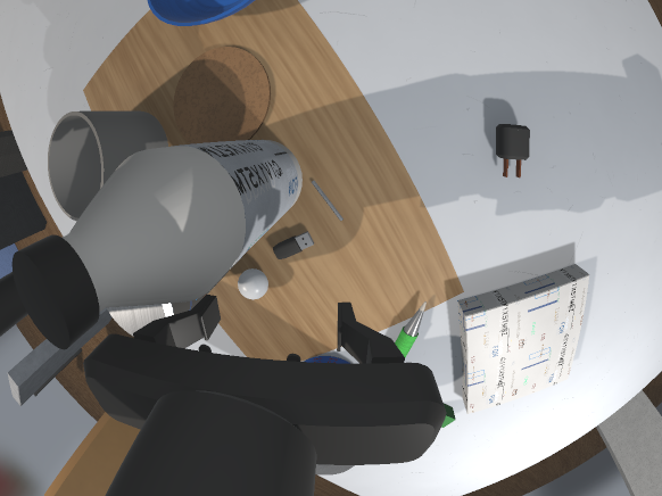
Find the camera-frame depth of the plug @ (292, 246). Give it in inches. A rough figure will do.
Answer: 10 in
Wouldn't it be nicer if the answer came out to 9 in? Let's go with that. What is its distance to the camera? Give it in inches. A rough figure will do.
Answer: 10 in
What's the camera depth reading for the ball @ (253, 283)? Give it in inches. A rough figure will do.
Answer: 10 in
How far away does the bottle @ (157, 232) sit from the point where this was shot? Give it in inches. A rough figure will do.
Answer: 3 in
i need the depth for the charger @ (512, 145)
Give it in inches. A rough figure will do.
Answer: 7 in
